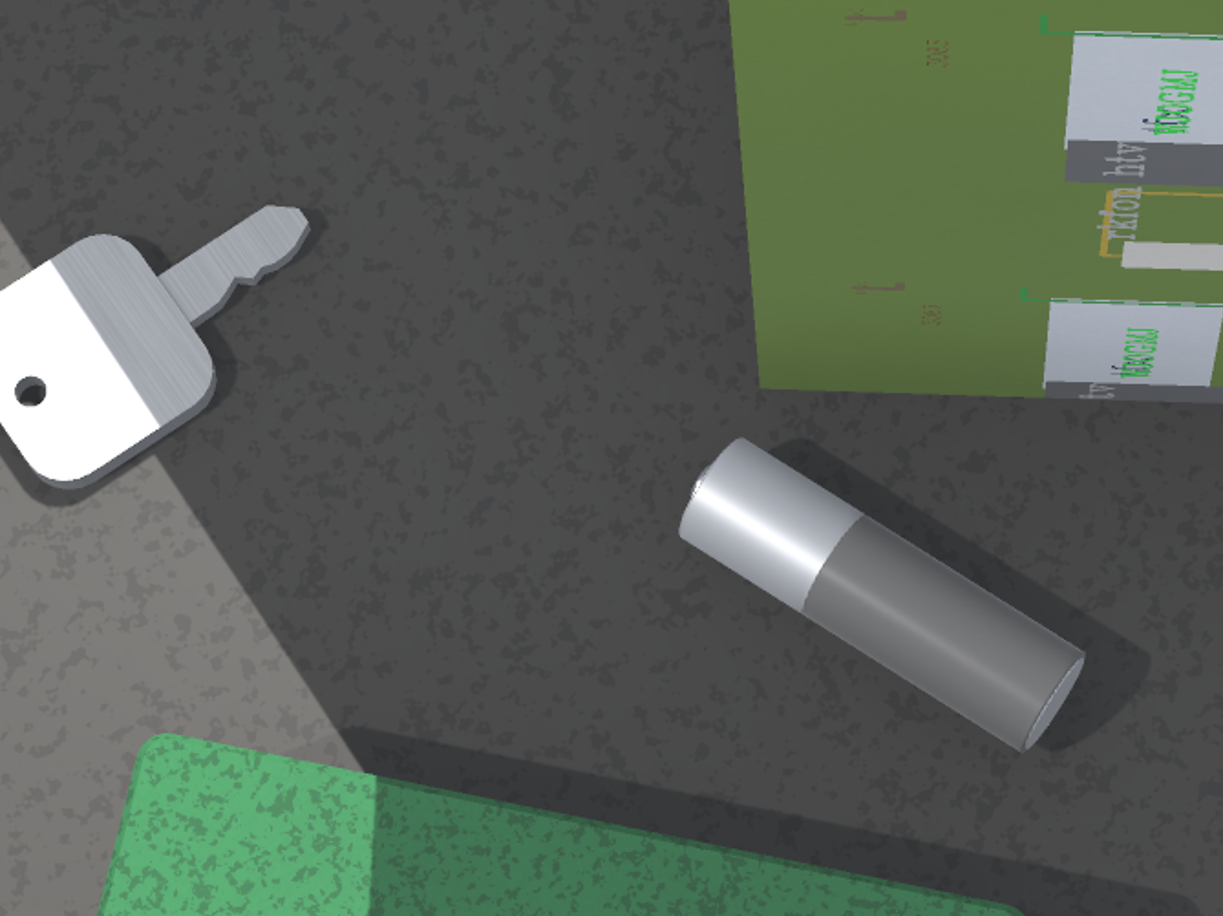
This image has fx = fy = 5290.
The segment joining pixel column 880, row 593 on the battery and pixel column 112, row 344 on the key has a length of 10 centimetres.
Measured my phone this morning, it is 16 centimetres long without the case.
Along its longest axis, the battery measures 5 centimetres.
